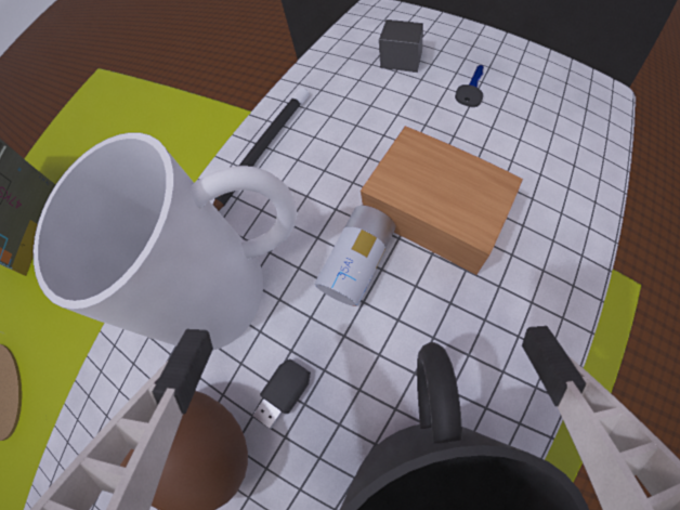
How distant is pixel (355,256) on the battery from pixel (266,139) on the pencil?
0.118 m

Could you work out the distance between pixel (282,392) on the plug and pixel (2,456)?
0.281 m

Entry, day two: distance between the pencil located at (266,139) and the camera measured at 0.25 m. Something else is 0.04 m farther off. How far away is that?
0.29 m

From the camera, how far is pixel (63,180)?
0.137 m

